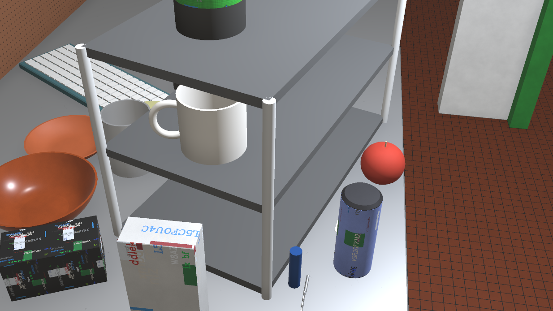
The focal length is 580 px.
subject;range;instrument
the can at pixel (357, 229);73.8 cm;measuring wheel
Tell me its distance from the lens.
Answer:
73.8 cm.
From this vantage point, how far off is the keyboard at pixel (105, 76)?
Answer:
119.9 cm.
